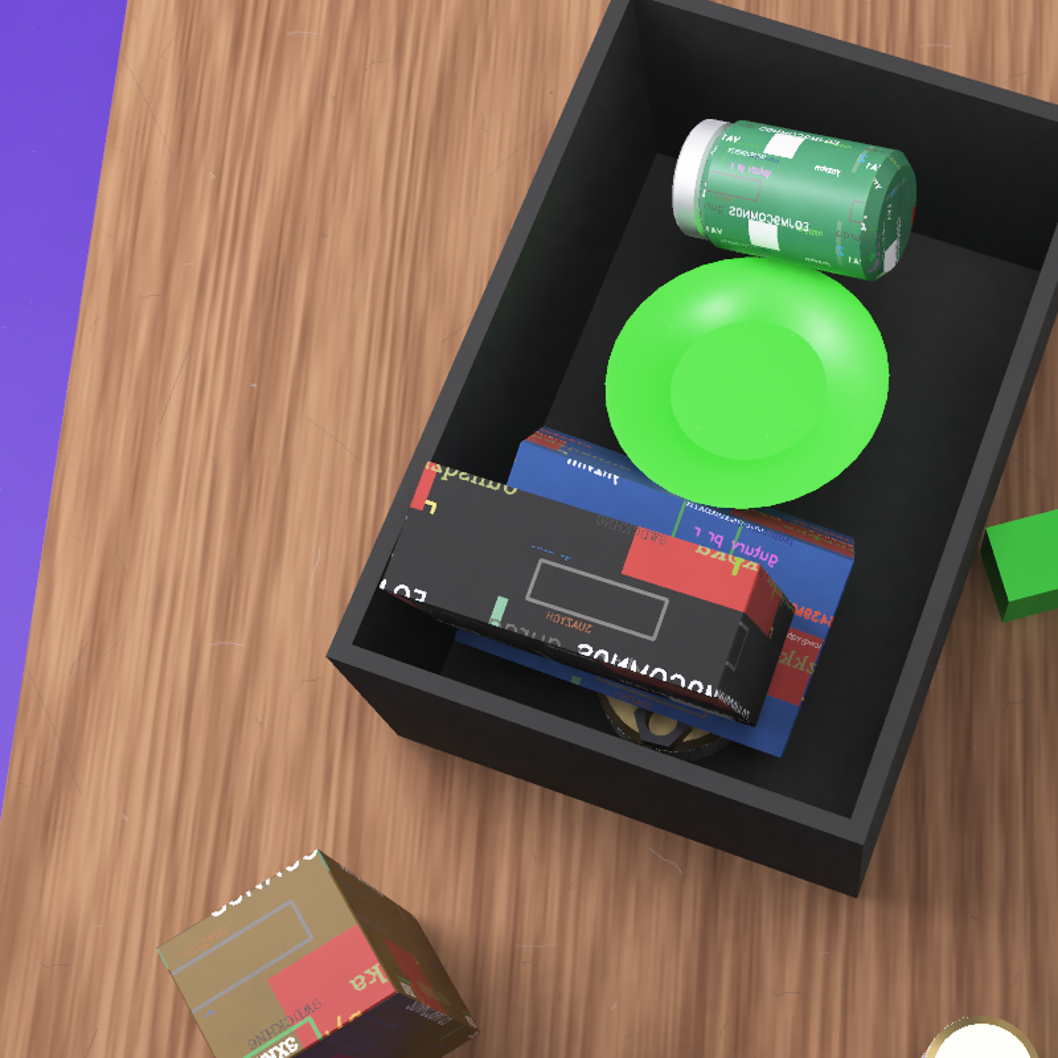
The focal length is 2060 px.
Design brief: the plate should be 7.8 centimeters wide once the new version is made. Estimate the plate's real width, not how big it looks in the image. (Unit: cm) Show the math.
Depth ≈ 101.3 cm
Edge pixels: (612, 353), (881, 413)
Apparent span = √((881 − 612)² + (413 − 353)²) = 276 px
Actual span = depth × apparent span ÷ focal length = 101.3 × 276 ÷ 2060 = 13.6 cm
